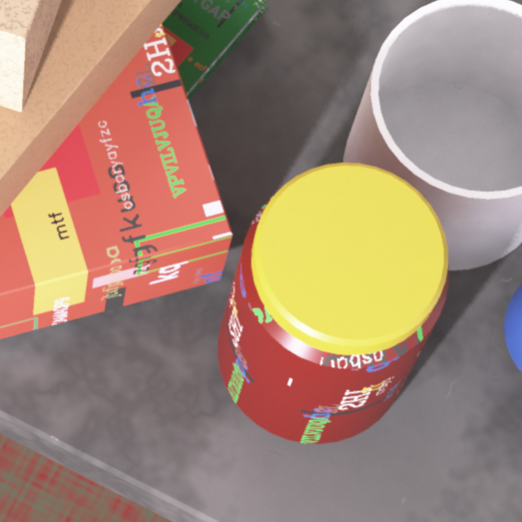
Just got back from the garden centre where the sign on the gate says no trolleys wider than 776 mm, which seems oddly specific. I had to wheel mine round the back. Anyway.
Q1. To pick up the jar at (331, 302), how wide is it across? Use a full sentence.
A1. Measured across, the jar at (331, 302) comes to 77 mm.

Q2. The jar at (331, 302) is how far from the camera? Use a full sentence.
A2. The z-distance from the camera to the jar at (331, 302) is 1035 mm.

